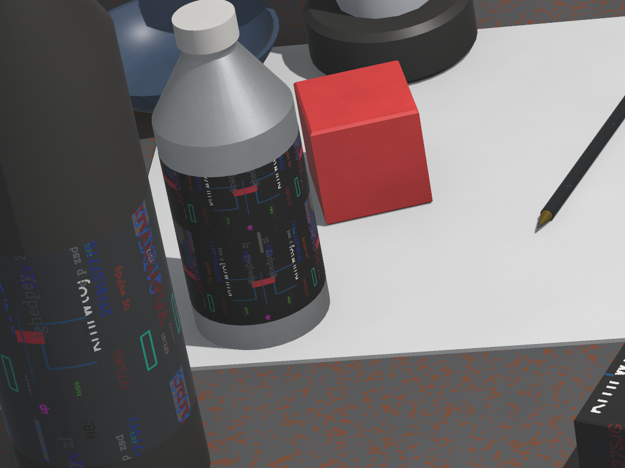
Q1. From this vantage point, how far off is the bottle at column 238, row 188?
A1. 50.2 inches

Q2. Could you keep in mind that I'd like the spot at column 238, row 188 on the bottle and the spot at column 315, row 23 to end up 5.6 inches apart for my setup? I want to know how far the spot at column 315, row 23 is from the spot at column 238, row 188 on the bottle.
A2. 10.6 inches

